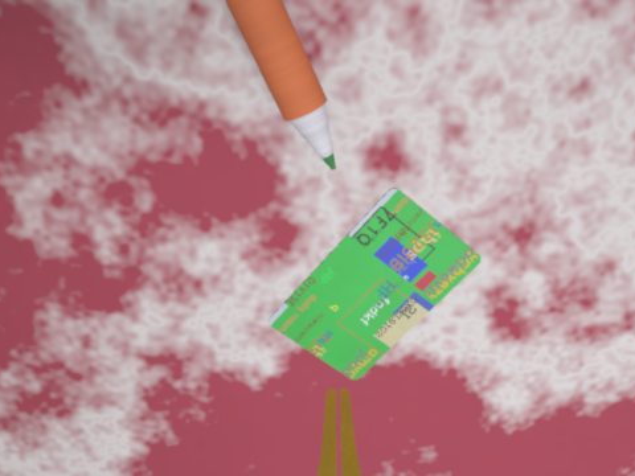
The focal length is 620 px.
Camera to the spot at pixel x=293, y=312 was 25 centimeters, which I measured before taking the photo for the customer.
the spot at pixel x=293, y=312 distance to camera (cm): 25
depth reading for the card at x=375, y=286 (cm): 24.5
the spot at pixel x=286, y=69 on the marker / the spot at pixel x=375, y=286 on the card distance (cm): 9.5
